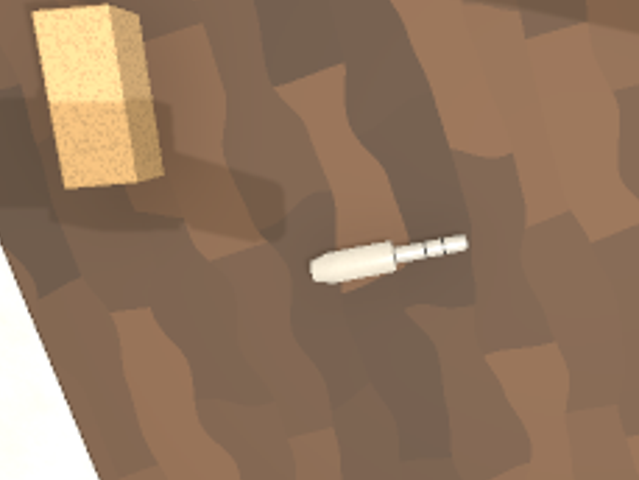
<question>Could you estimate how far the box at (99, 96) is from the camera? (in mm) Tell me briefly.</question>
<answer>Roughly 329 mm.</answer>
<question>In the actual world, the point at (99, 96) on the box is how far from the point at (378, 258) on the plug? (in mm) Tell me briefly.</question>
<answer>They're about 117 mm apart.</answer>
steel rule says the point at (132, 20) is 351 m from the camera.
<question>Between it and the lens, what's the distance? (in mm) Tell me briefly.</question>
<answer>I think there's been a mix-up: it looks like 351 mm, not 351 m.</answer>
